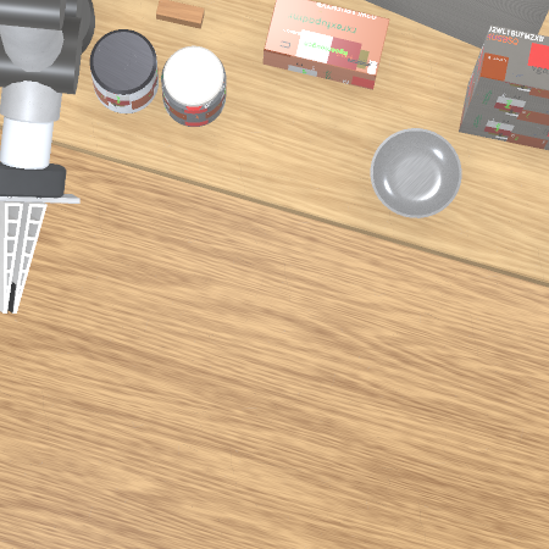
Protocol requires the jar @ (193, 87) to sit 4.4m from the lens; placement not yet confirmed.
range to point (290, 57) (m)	3.35
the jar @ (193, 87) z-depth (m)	3.29
